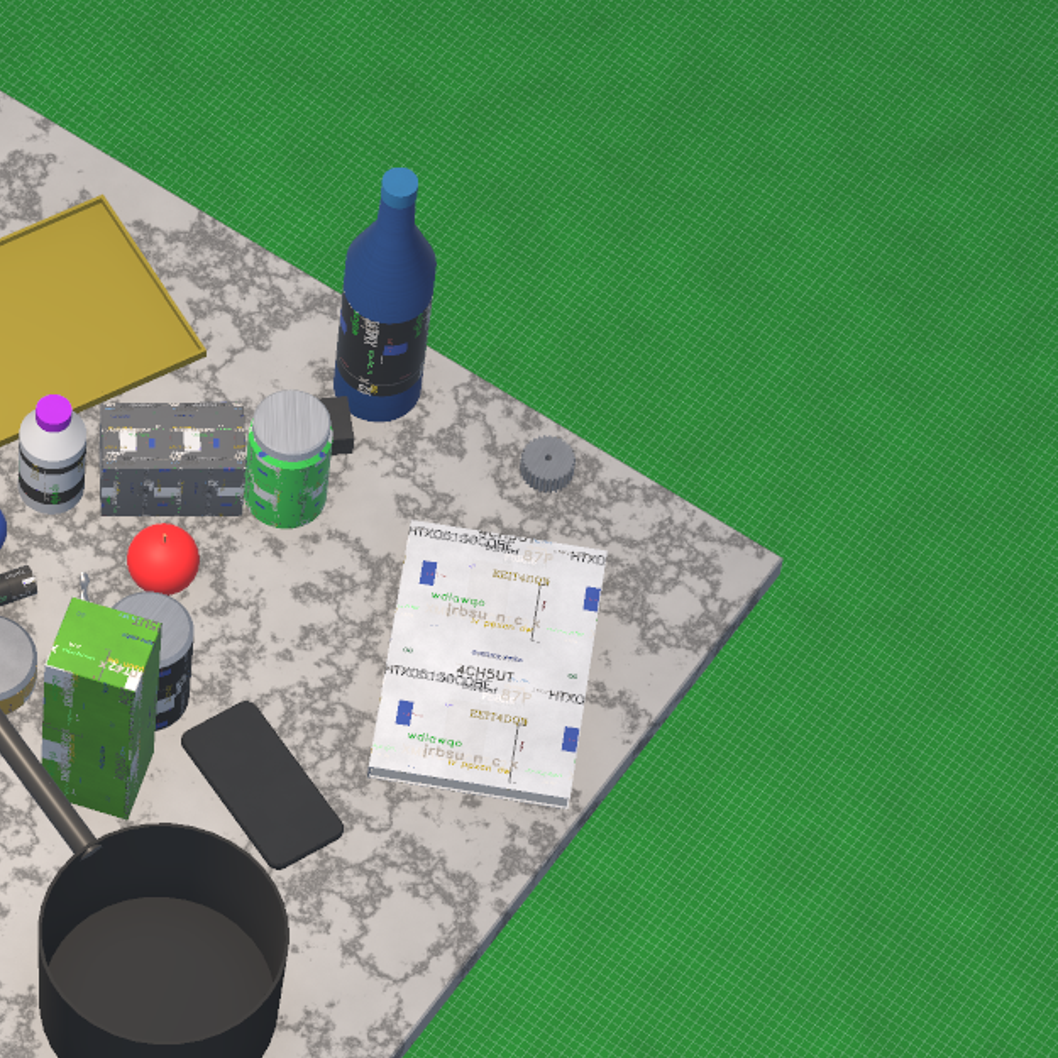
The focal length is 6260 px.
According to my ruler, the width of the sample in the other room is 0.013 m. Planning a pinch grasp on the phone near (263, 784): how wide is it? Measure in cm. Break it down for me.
Depth ~ 515.6 cm
Edges: (229, 809), (295, 761)
Size in the image = sqrt((295 - 229)**2 + (809 - 761)**2) = 82 px
True size = depth * size in the image / focal length = 515.6 * 82 / 6260 = 6.8 cm
